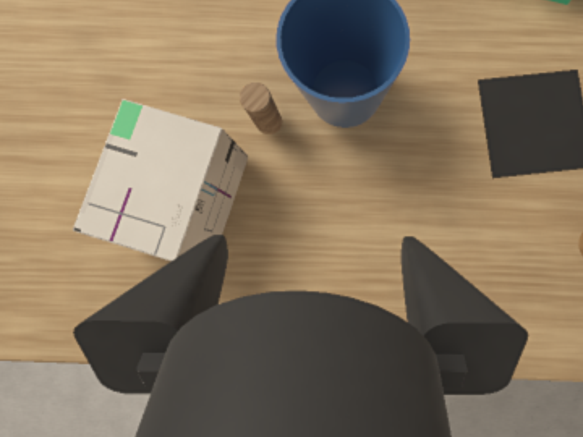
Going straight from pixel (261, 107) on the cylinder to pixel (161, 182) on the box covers 8.9 cm.
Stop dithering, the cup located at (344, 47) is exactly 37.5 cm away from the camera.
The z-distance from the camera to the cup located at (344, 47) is 37.5 cm.
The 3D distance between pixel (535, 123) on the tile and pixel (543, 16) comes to 10.1 cm.
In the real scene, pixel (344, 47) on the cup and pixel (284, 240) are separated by 17 cm, point to point.
